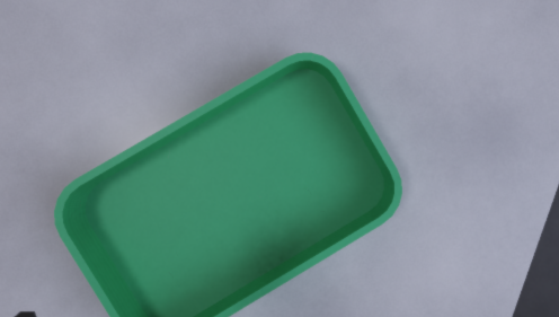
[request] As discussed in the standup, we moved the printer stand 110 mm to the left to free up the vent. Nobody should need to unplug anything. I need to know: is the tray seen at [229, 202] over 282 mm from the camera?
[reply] no
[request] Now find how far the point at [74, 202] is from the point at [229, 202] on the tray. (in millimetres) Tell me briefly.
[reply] Close to 62 mm.
